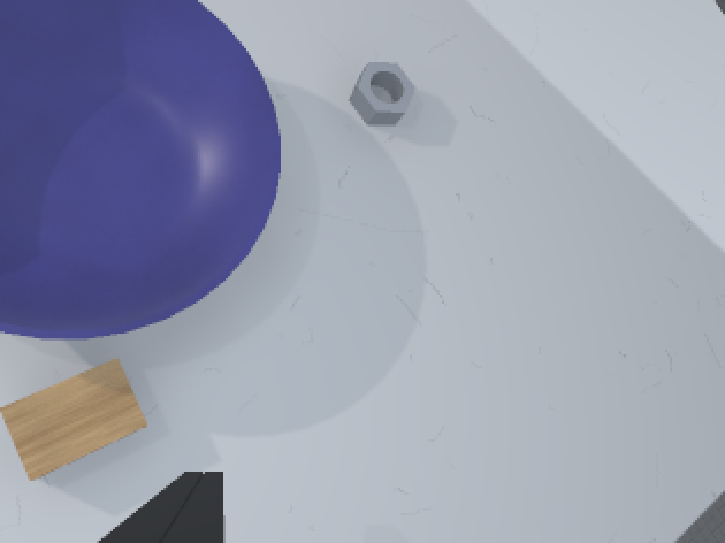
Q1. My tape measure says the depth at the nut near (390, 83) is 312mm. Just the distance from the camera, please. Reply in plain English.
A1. According to the information above, 312mm.

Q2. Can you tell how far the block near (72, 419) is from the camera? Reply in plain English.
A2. The camera is 222mm from the block near (72, 419).

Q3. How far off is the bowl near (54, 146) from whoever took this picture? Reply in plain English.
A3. Depth: 254mm.

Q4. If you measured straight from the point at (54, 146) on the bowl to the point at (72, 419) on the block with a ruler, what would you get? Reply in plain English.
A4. It comes to 110mm.

